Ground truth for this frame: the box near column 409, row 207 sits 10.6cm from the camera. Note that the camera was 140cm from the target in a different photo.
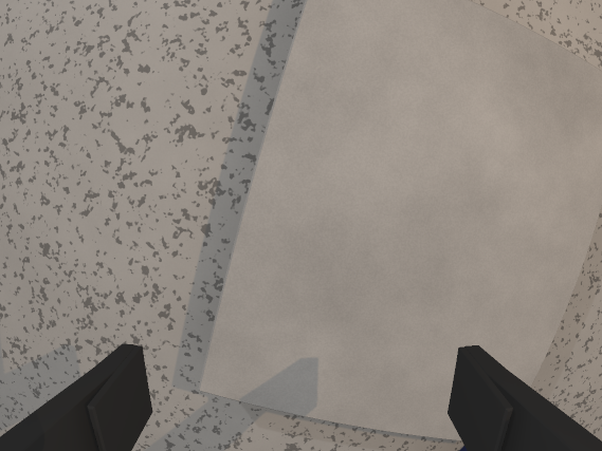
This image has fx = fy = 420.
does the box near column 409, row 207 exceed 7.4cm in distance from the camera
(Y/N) Y
